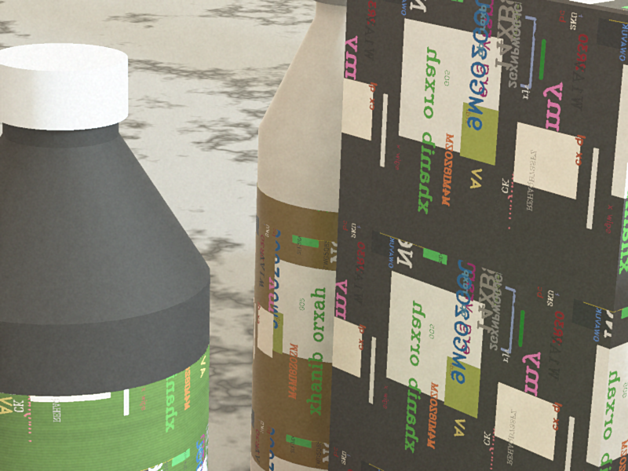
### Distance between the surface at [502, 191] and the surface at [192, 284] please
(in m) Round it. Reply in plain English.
Roughly 0.08 meters in a straight line.

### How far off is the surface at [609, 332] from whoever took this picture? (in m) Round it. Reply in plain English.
About 0.38 meters from the camera.

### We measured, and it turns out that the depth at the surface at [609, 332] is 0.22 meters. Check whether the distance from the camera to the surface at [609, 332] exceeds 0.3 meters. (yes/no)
No

